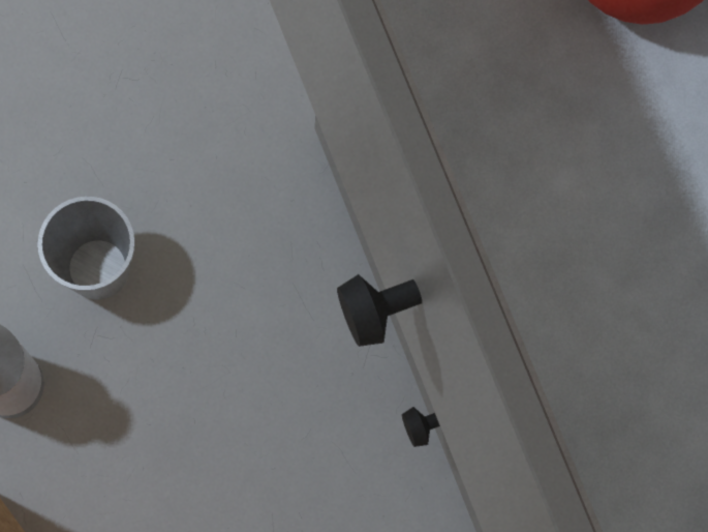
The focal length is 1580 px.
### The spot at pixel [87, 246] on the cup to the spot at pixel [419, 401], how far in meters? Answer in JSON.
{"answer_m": 0.272}

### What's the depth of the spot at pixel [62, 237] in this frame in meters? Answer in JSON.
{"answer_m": 1.134}

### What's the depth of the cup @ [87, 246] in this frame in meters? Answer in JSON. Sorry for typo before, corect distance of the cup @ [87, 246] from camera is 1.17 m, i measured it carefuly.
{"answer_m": 1.17}

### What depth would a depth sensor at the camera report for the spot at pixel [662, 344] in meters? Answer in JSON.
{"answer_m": 0.672}

